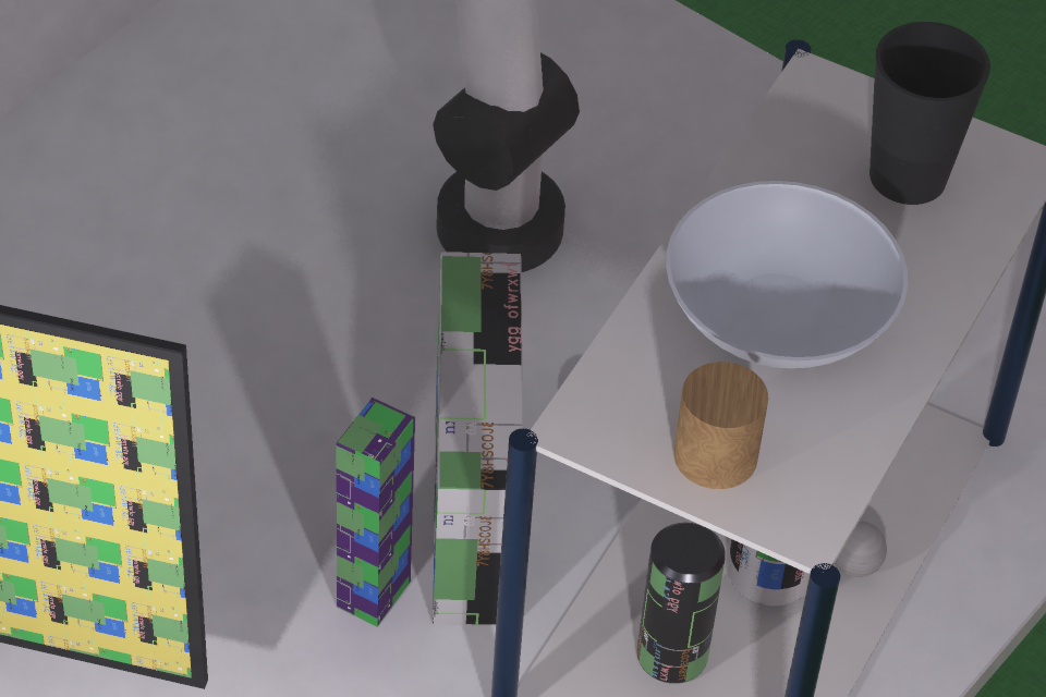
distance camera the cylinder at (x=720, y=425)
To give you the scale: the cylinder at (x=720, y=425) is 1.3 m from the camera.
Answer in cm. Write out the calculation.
Distance from the camera ~ 130.0 cm (as stated)
No estimate is needed, so the answer is 130.0 cm.
